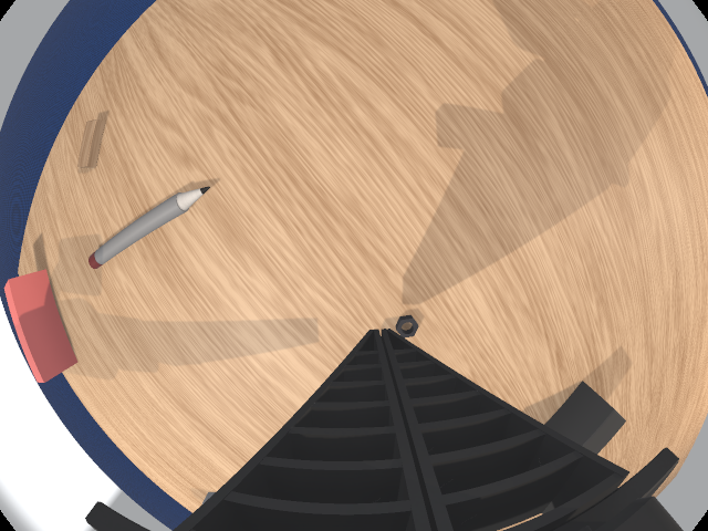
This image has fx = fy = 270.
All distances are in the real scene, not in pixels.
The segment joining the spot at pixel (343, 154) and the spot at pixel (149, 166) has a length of 118 mm.
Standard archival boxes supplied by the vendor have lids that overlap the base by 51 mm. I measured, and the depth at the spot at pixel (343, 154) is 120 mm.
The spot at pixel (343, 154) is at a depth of 120 mm.
